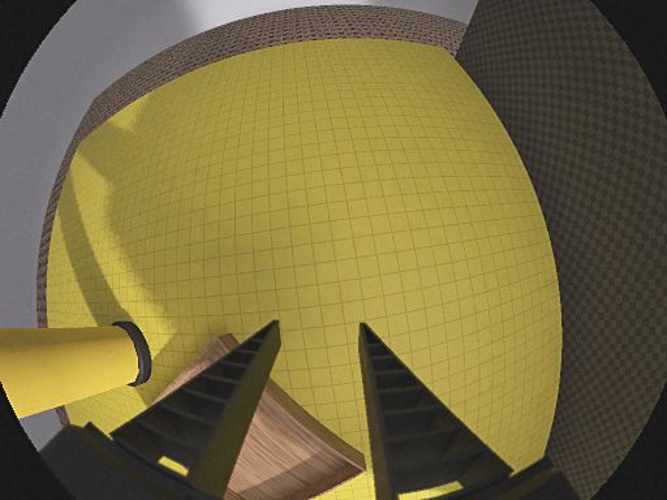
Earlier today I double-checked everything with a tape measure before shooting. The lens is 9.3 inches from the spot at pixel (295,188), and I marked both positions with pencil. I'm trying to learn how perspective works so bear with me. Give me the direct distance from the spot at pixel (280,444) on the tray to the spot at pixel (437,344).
8 inches
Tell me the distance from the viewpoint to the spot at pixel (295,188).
9.3 inches
